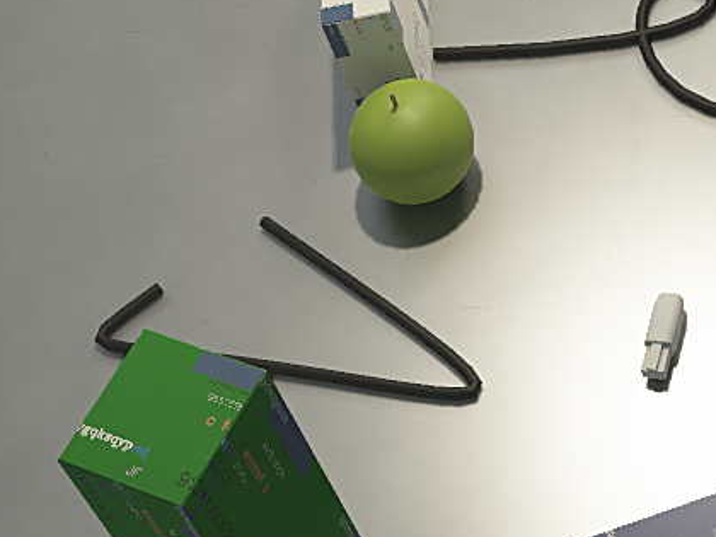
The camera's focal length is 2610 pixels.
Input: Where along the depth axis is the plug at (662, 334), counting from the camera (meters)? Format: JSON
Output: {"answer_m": 1.26}
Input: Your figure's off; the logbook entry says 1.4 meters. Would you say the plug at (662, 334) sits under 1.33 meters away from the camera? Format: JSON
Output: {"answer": false}
